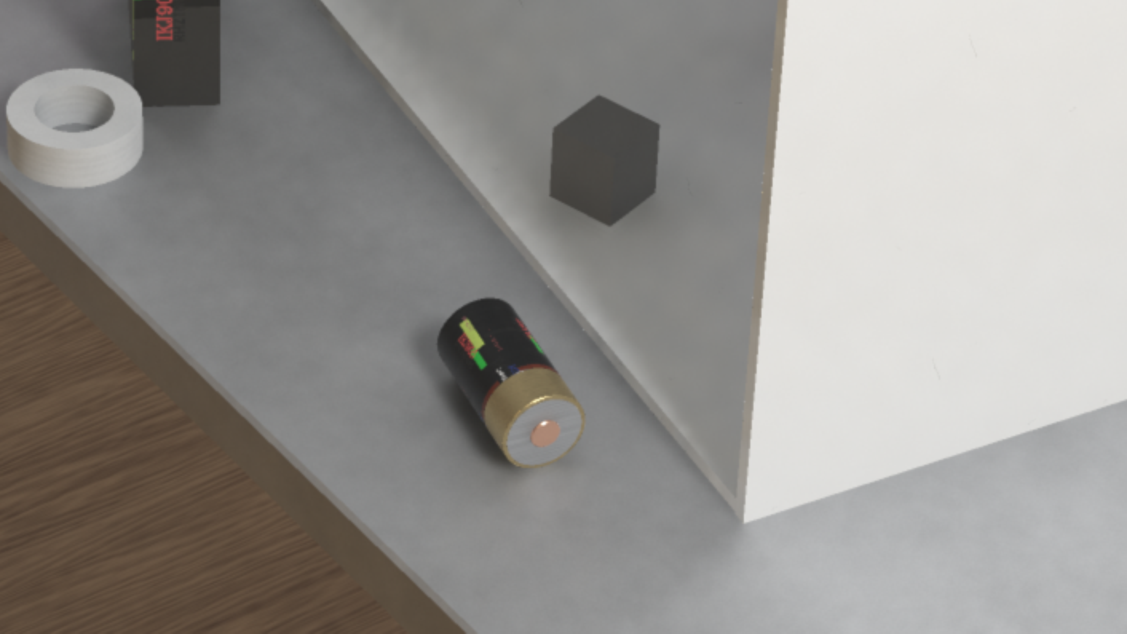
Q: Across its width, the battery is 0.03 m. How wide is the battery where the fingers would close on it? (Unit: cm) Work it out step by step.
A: Physical size: about 3.0 cm (given)
So the width is 3.0 cm.
